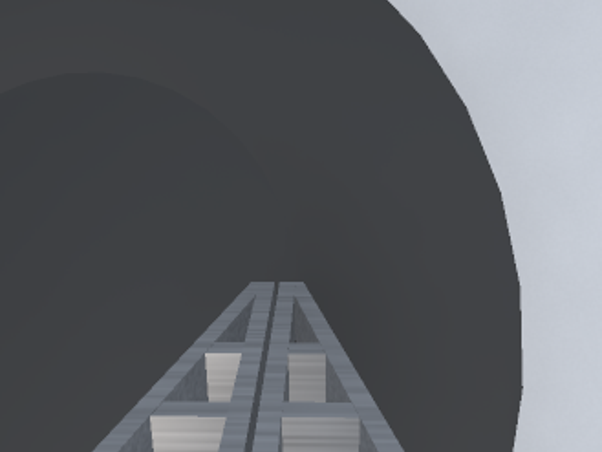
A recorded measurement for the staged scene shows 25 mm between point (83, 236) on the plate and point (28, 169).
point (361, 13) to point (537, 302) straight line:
75 mm
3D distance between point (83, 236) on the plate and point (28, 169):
25 mm
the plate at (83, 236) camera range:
151 mm
